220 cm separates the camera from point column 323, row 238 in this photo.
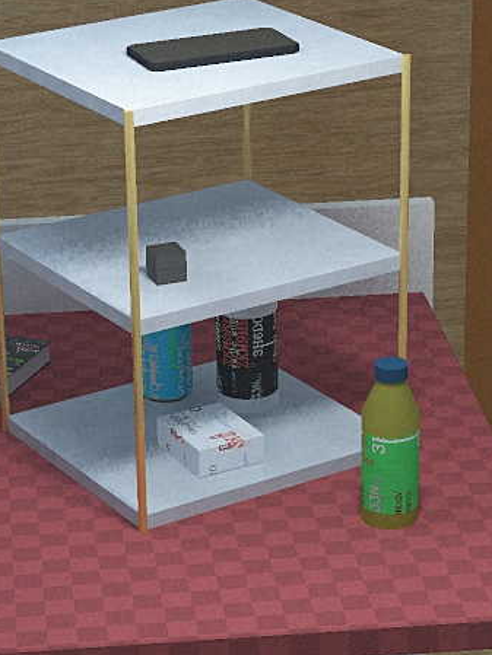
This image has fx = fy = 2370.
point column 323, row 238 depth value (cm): 220
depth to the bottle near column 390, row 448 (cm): 206
